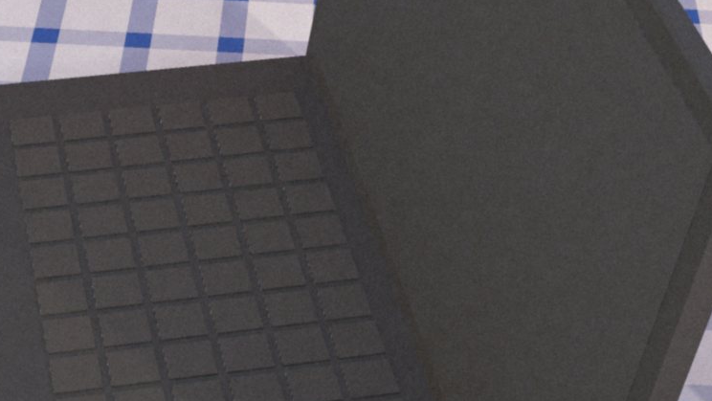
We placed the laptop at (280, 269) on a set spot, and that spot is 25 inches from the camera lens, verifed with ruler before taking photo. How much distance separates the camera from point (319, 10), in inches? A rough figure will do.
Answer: The camera is 28 inches from point (319, 10).
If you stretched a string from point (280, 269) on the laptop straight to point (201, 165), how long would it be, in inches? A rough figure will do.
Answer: I get 2 inches.
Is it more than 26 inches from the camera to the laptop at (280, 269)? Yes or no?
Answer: no
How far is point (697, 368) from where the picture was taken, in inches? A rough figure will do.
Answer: That's 25 inches.
